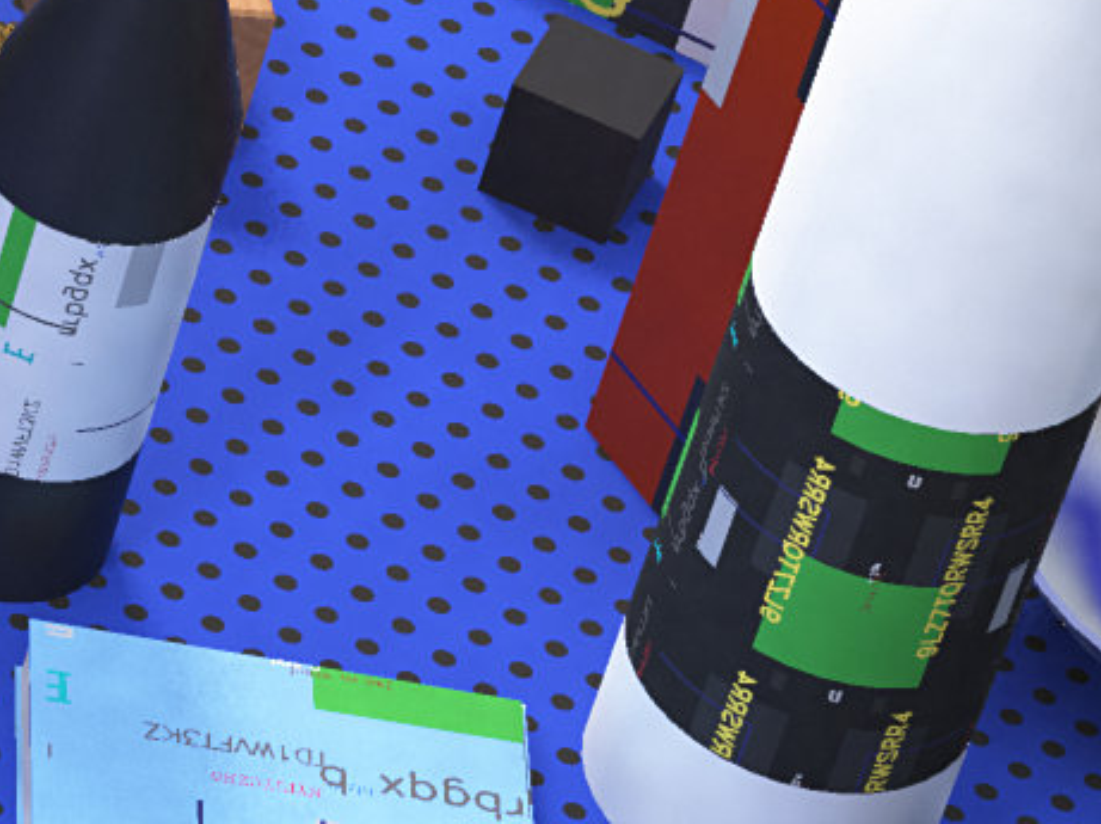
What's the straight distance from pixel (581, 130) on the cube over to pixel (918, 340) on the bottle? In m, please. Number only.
0.29
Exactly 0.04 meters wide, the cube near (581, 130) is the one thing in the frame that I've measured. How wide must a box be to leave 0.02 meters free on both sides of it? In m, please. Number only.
0.08
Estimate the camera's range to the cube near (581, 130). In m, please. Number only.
2.66
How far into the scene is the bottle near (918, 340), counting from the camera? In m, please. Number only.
2.38
